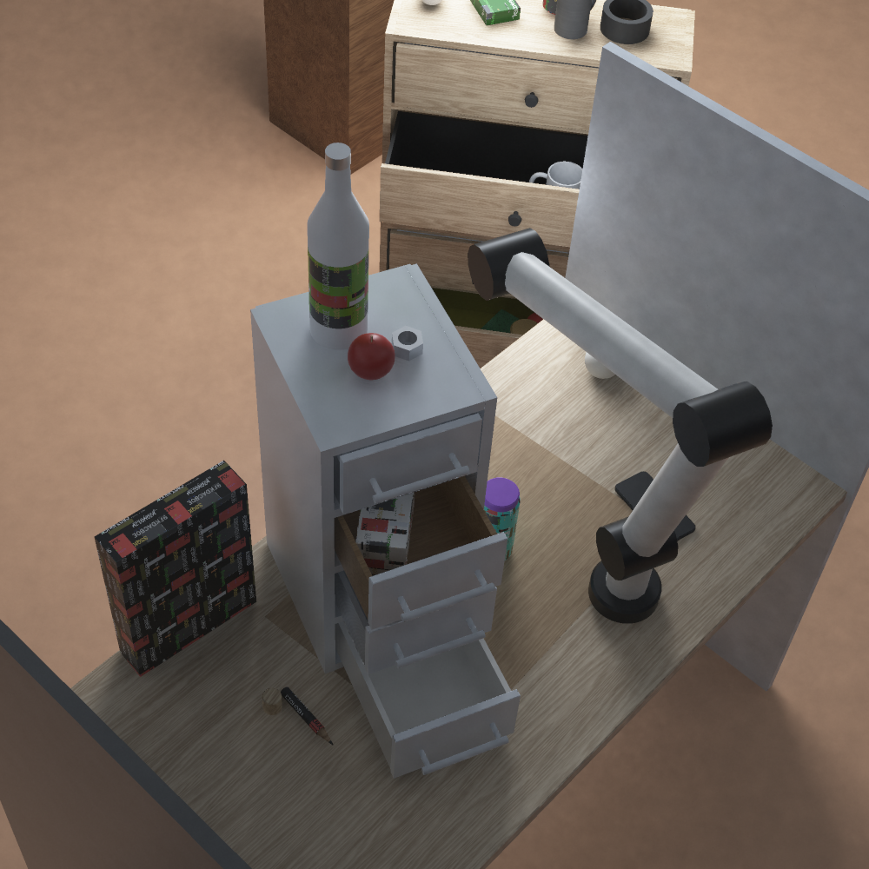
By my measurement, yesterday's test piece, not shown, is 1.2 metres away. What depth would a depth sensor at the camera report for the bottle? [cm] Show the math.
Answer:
Actual size ≈ 7.4 cm
Endpoints: (308, 246), (368, 246)
Size in pixels = 368 - 308 = 60 px
Focal length ≈ 1490 px
Distance = focal length * actual size / size in pixels = 1490 * 7.4 / 60 = 183.8 cm
